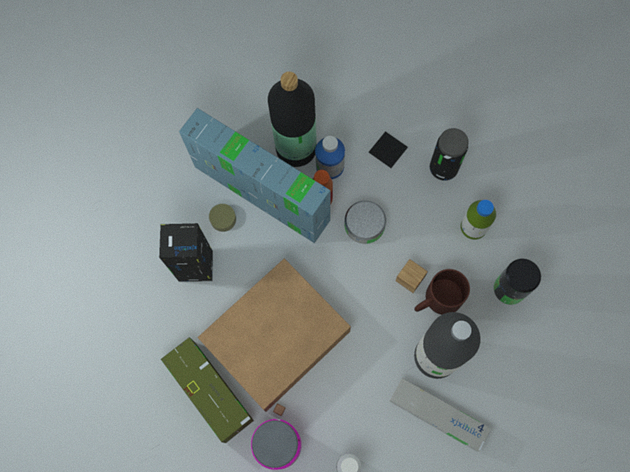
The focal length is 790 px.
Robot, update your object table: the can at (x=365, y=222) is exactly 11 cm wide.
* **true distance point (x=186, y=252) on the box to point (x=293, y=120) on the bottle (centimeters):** 41
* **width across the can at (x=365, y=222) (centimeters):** 11
